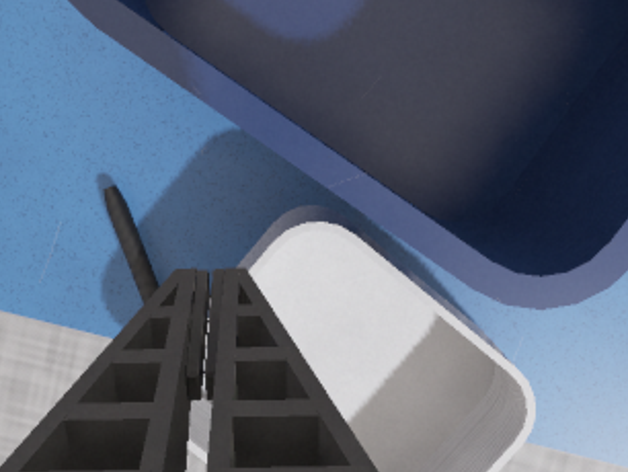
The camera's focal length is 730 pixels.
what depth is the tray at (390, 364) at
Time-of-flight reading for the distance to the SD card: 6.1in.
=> approximately 9.7in
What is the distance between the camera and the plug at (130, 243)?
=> approximately 9.1in
